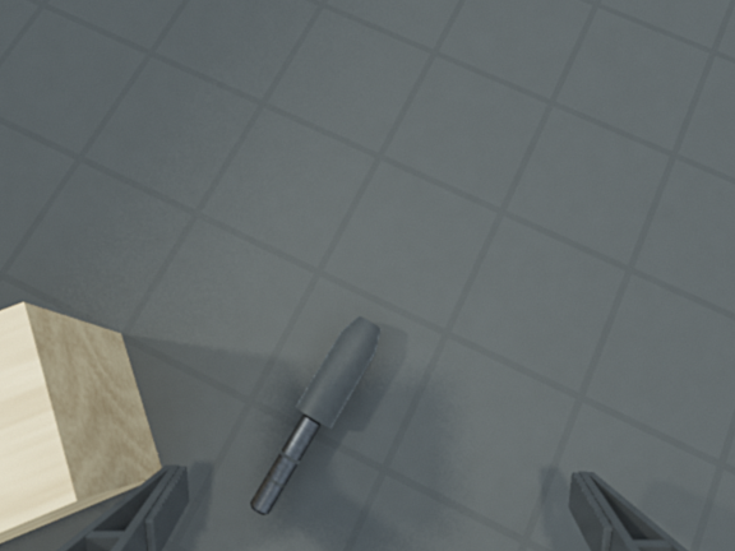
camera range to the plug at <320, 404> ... 16.2 cm.
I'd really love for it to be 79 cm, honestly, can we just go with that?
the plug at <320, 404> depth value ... 16.2 cm.
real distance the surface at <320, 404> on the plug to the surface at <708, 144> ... 16.1 cm.
